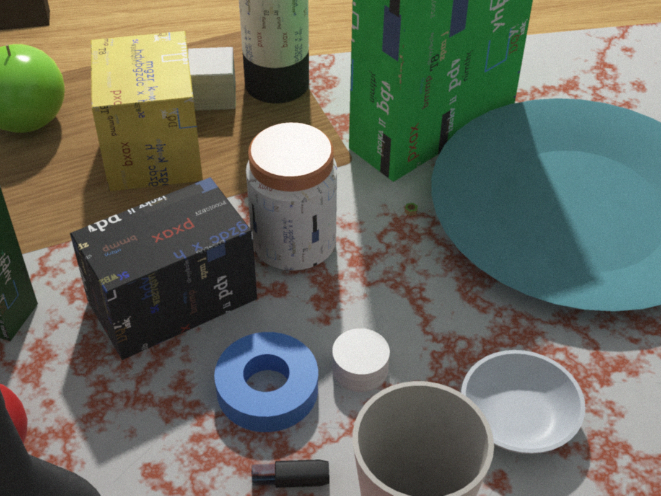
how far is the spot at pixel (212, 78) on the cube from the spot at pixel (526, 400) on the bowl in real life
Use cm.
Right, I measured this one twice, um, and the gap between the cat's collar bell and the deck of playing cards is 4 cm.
That's roughly 40 cm.
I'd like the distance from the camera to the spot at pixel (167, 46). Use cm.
Somewhere near 83 cm.
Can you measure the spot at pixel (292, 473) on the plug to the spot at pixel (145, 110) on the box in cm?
31 cm
